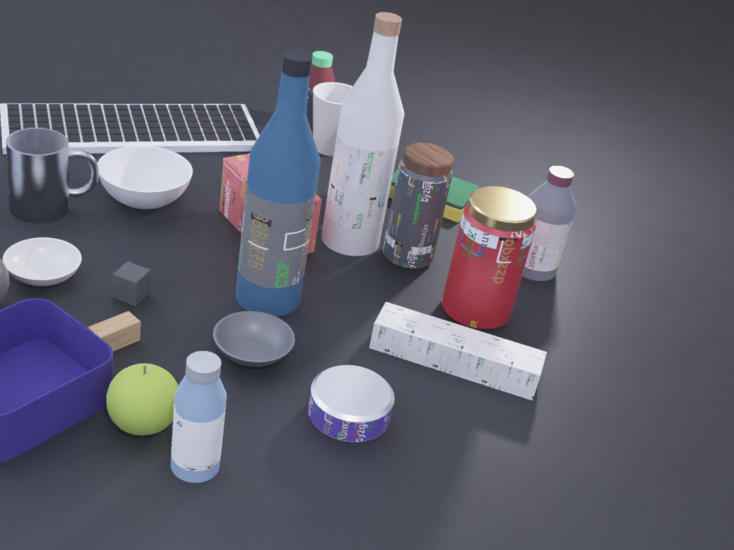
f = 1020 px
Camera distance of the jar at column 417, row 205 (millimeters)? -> I'd say 1224 millimetres.
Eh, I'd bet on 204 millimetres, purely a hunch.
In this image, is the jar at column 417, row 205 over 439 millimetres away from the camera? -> Yes
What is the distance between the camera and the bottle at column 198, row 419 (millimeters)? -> 890 millimetres or so.
